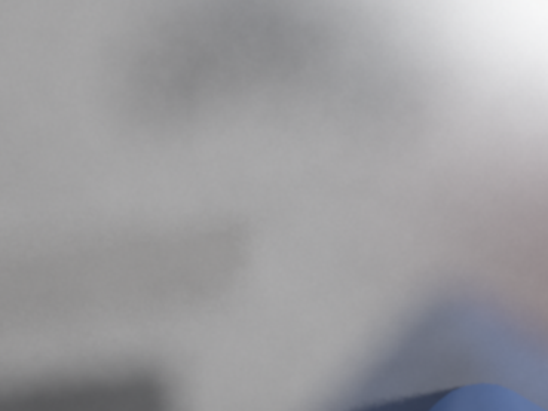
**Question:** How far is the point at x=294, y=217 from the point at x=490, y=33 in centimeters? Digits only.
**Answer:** 7

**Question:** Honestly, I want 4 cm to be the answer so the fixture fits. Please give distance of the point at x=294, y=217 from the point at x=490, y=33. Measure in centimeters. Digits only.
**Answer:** 7

